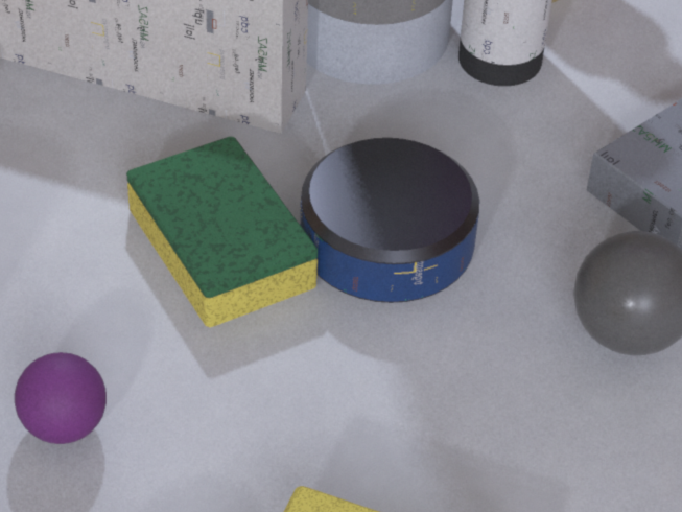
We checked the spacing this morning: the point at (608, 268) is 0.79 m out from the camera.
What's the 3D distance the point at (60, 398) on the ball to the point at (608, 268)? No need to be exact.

0.25 m.

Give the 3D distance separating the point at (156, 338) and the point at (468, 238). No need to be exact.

0.15 m.

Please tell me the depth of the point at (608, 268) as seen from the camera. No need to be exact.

0.79 m.

